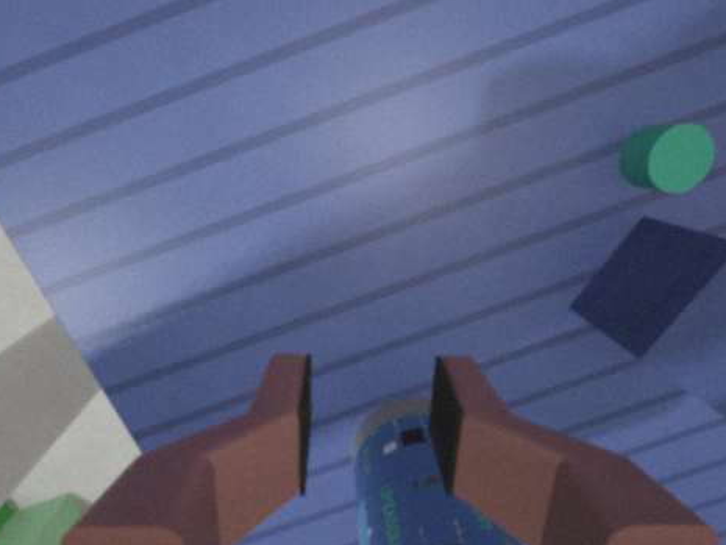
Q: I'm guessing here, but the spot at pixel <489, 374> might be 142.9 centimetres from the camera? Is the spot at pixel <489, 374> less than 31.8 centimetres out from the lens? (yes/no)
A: Yes
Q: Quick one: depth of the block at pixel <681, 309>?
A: Around 18 centimetres
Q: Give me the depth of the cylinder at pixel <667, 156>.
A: Around 19.7 centimetres
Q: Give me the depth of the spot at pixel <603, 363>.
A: Around 24.9 centimetres
